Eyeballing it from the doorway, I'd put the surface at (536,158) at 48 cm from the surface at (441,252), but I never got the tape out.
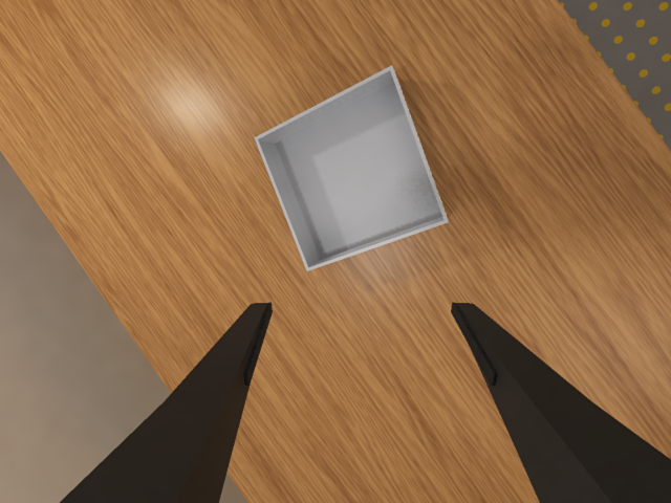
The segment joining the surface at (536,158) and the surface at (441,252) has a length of 11.1 cm.
